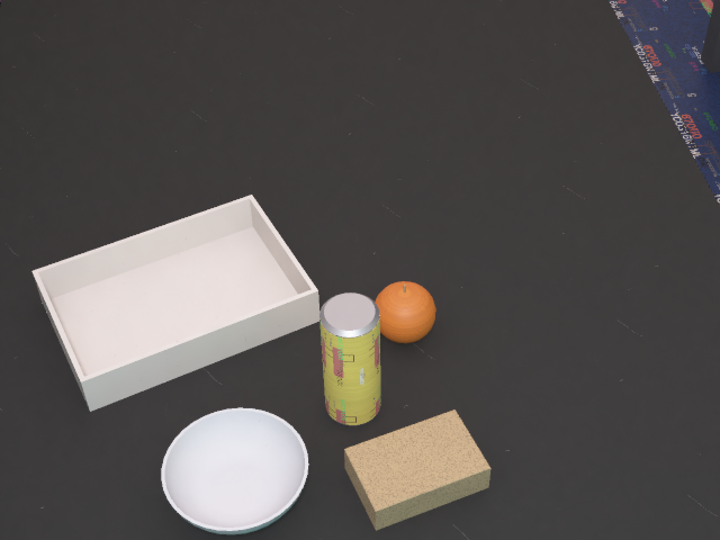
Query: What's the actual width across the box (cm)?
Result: Around 7.5 centimetres
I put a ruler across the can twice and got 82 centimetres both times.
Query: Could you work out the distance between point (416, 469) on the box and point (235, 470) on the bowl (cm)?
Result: Around 16.7 centimetres
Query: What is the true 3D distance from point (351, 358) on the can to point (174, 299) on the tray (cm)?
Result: Around 27.1 centimetres
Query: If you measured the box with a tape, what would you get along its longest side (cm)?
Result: Around 11.4 centimetres
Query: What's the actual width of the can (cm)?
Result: 82 centimetres can't be right. It looks like about 5 centimetres.
